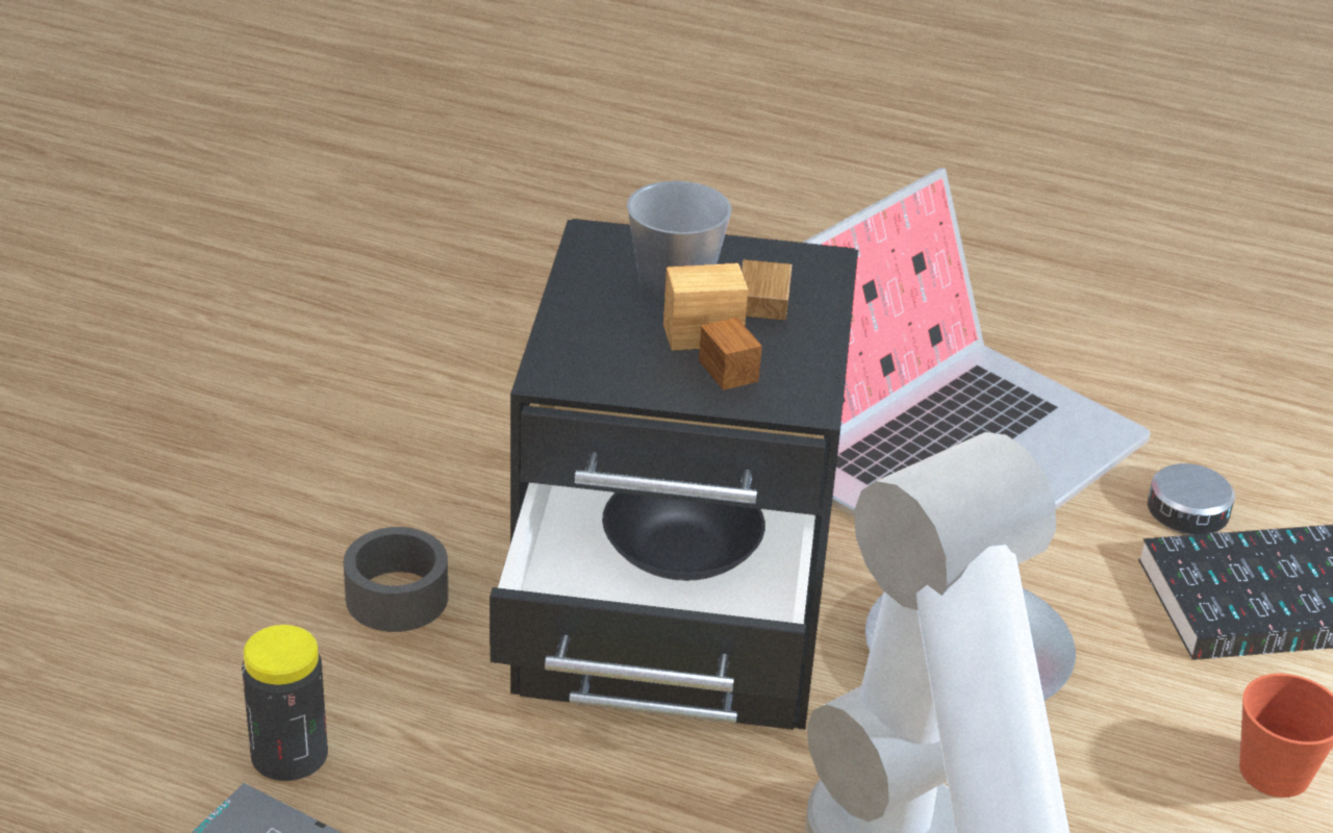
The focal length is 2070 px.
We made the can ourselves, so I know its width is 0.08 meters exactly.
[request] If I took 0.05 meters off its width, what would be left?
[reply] It works out to 0.03 meters.
